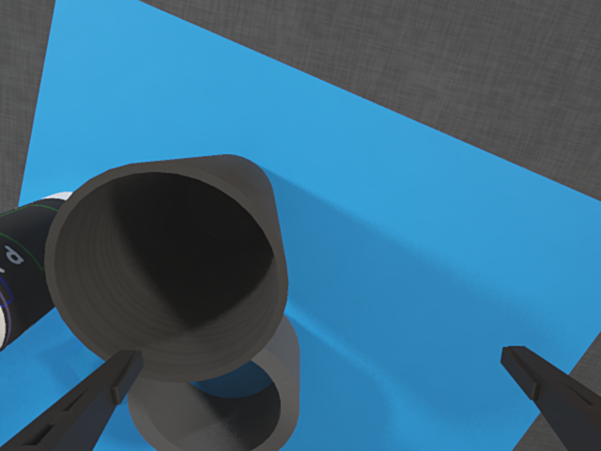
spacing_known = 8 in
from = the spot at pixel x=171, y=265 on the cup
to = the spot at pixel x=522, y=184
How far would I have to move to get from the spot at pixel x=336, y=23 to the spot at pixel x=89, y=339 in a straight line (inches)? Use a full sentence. The segment joining the spot at pixel x=336, y=23 and the spot at pixel x=89, y=339 has a length of 7.3 in.
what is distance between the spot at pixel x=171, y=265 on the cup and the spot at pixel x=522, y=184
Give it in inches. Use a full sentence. A string stretched from the spot at pixel x=171, y=265 on the cup to the spot at pixel x=522, y=184 would measure 8 in.
